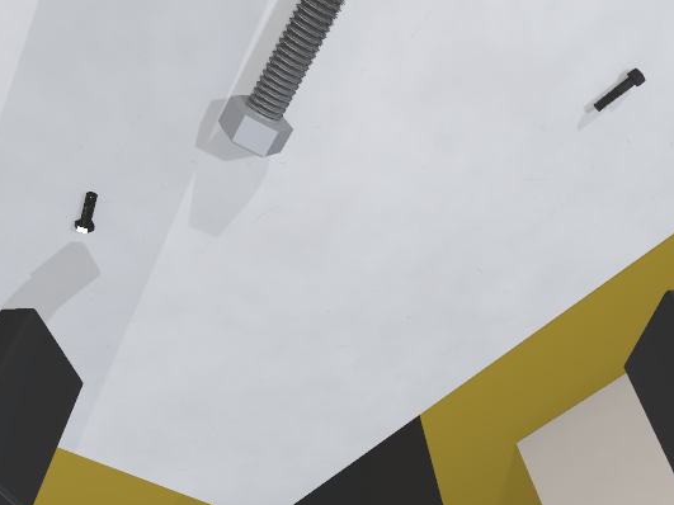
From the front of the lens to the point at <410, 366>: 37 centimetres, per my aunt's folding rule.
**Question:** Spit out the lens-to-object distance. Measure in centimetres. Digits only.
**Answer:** 37

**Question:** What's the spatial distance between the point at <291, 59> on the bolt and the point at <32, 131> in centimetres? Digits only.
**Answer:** 13

